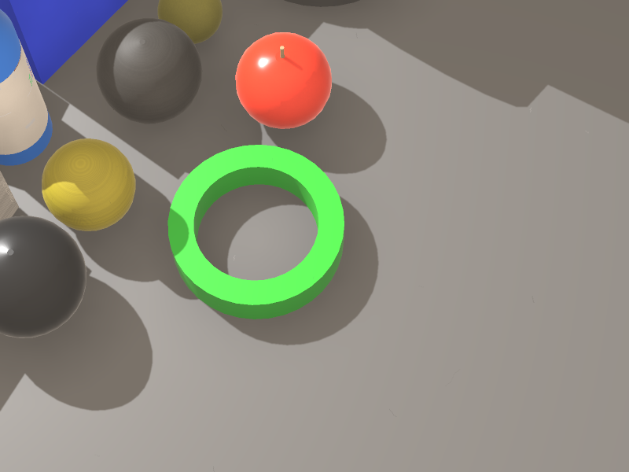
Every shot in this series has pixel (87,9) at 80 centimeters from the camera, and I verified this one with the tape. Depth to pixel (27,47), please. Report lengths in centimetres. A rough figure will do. The depth is 77 centimeters.
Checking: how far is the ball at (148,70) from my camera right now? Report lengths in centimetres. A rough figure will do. That's 74 centimeters.
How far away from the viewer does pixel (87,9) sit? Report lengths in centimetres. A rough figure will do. That's 80 centimeters.
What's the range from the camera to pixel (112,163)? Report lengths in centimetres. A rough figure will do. It's 73 centimeters away.
